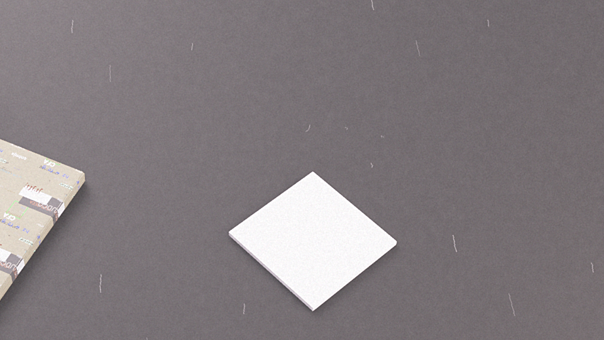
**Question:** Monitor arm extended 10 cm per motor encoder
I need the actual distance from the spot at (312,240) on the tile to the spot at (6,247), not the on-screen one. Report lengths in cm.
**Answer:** 24

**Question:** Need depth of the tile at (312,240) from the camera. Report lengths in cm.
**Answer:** 92.4

